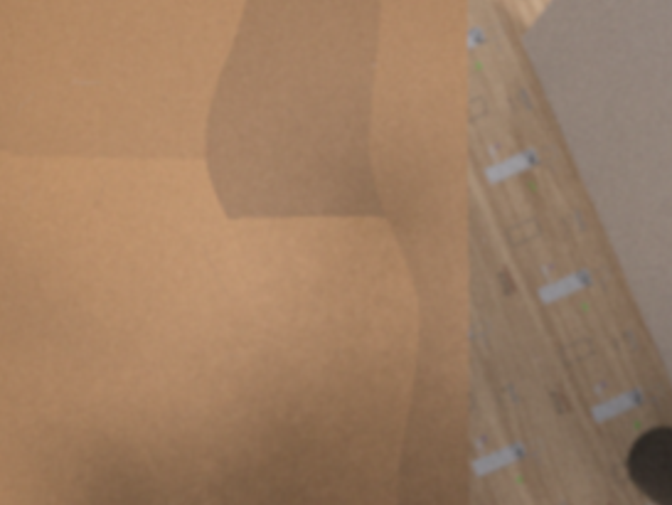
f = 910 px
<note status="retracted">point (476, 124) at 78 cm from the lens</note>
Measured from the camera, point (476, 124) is 108.6 cm away.
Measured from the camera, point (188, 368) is 28.3 cm away.
